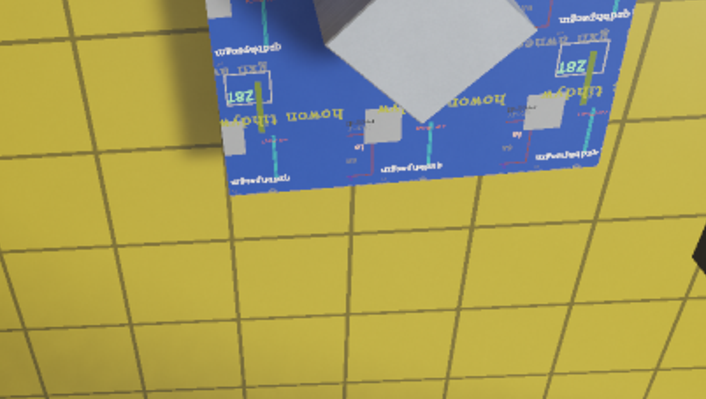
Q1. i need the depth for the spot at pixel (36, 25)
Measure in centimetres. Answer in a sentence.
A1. The range from the camera to the spot at pixel (36, 25) is 26 centimeters.

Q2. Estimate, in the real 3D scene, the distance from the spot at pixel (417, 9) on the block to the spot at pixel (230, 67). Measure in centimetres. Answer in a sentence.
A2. Taking depth into account, the spot at pixel (417, 9) on the block and the spot at pixel (230, 67) are 7.7 centimeters apart.

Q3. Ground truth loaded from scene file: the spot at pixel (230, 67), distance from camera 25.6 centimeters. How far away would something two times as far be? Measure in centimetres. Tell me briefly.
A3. Going by the figure you gave, it's 51.2 centimeters.

